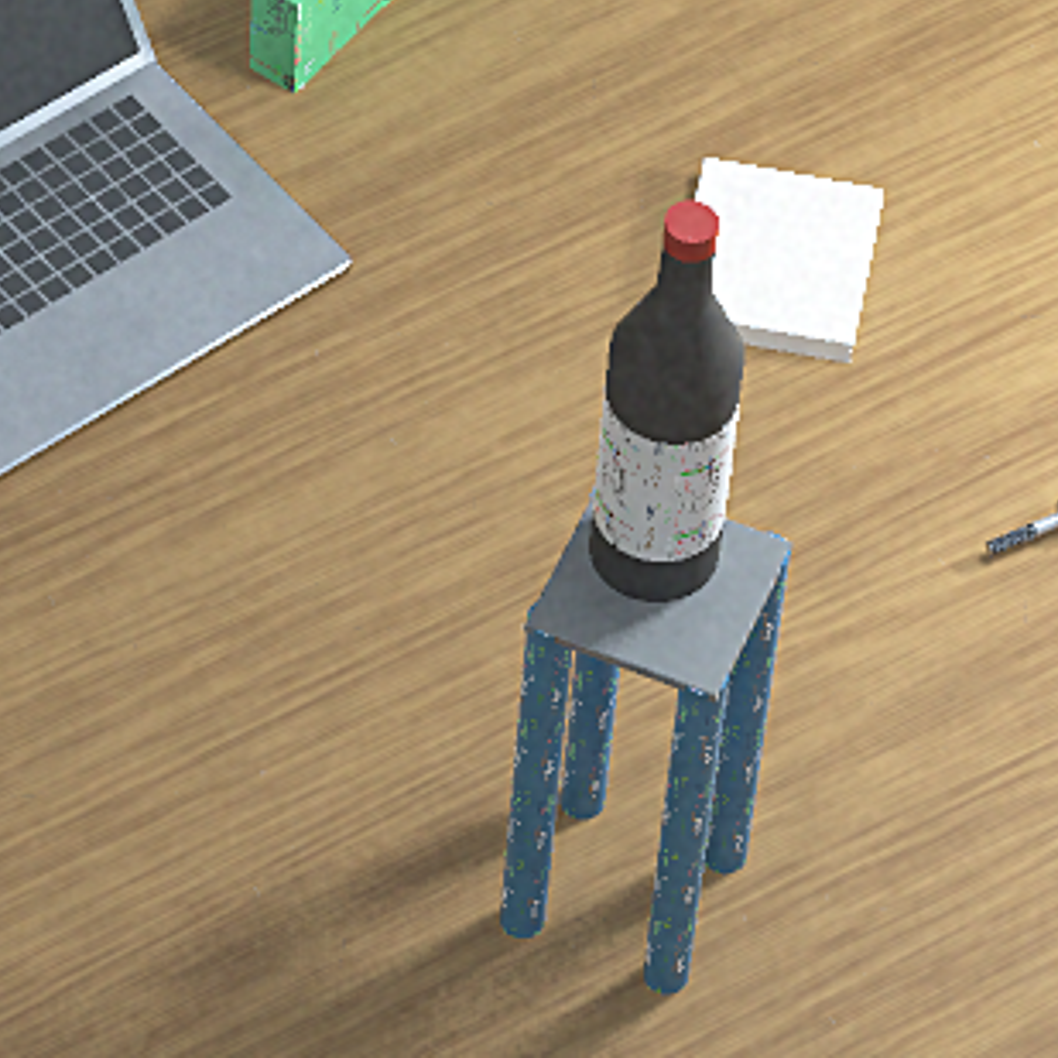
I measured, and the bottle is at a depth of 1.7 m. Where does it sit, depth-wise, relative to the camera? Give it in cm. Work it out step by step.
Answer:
Depth = 170.0 cm (given)
Answer: 170.0 cm
